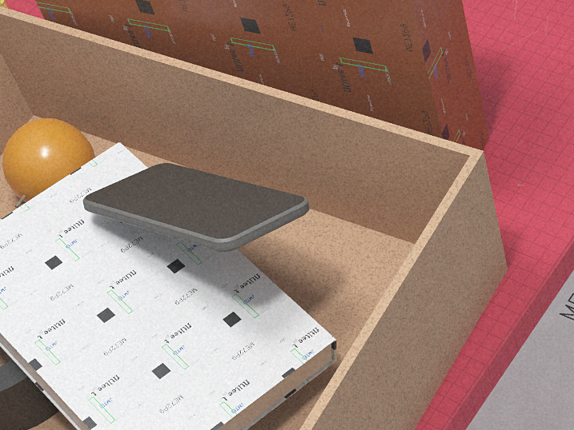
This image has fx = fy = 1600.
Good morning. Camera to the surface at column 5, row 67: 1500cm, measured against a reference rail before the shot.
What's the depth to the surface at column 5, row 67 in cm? That 1500cm doesn't fit this picture. I'd estimate 115.9cm.
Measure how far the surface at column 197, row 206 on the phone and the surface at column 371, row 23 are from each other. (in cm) around 15.2cm
